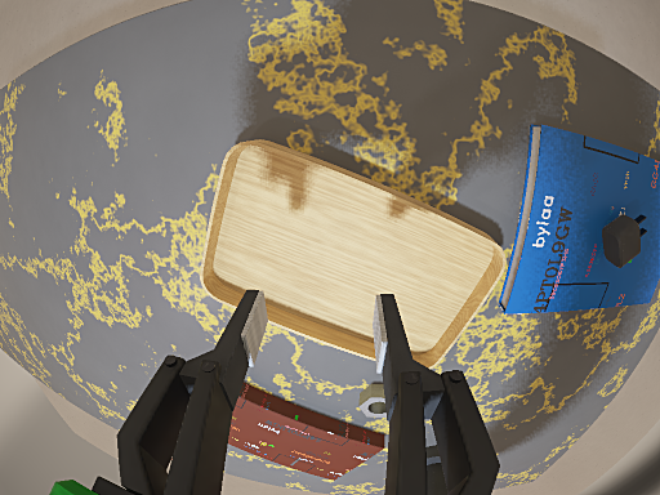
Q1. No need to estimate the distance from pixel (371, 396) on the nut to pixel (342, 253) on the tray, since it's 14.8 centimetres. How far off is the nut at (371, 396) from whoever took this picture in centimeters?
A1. 25.7 centimetres

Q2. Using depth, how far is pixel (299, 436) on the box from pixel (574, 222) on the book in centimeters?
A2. 34.9 centimetres

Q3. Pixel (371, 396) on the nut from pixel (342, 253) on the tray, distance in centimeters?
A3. 14.8 centimetres

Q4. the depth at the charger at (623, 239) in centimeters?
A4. 14.4 centimetres

